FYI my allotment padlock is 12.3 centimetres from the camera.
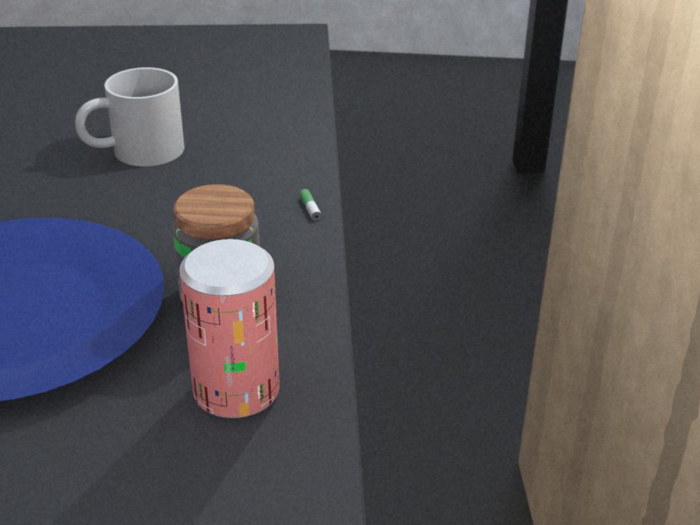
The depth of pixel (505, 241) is 253.3 centimetres.
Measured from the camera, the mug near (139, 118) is 103 centimetres away.
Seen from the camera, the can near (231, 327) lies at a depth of 70.1 centimetres.
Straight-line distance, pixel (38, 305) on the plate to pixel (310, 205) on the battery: 27.3 centimetres.
